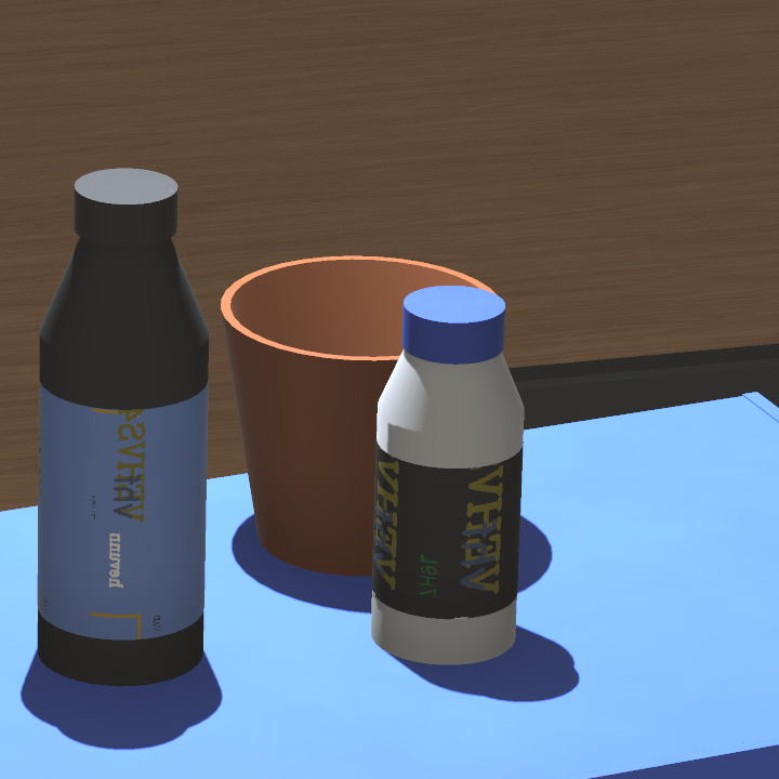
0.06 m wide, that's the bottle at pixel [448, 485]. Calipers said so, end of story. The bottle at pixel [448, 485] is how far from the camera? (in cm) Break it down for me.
Actual size ≈ 6.0 cm, as given
Opposite edges: (376, 472), (520, 478)
Size in the image = √((520 - 376)² + (478 - 472)²) = 144 px
Focal length ≈ 6240 px
Distance = focal length · actual size / size in the image = 6240 · 6.0 / 144 = 260.0 cm
